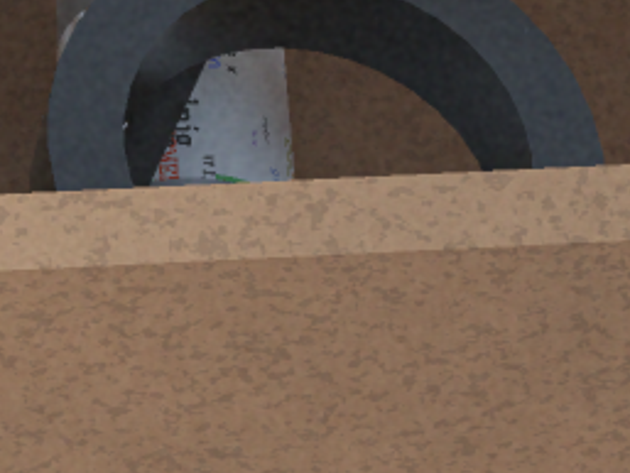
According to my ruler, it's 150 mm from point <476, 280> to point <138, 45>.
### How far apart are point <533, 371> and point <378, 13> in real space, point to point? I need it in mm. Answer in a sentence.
A string stretched from point <533, 371> to point <378, 13> would measure 149 mm.

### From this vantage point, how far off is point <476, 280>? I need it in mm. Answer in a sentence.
Seen from the camera, point <476, 280> lies at a depth of 584 mm.

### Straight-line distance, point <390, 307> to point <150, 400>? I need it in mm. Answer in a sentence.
From point <390, 307> to point <150, 400> it is 48 mm.

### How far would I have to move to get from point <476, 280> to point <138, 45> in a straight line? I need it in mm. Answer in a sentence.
In the real scene, point <476, 280> and point <138, 45> are separated by 150 mm, point to point.

